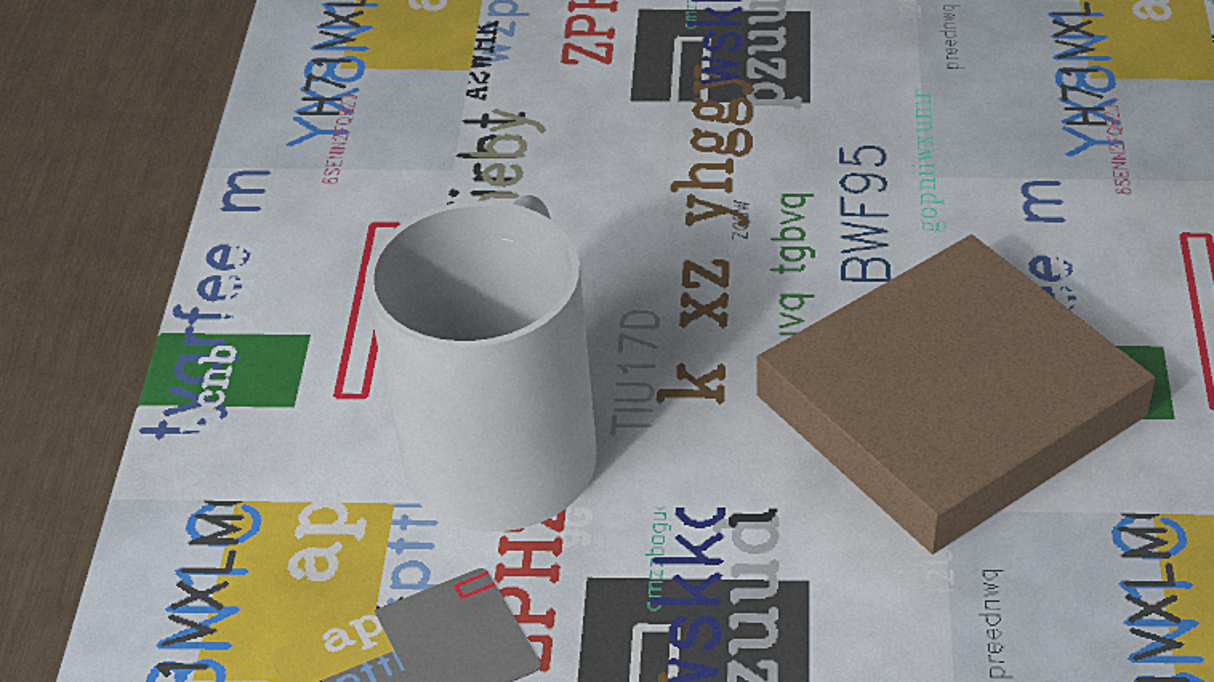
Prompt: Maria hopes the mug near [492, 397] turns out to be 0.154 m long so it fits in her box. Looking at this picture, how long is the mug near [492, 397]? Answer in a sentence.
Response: I'd put the mug near [492, 397] at 0.124 m.

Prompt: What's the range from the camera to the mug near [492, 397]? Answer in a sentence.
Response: That's 0.707 m.

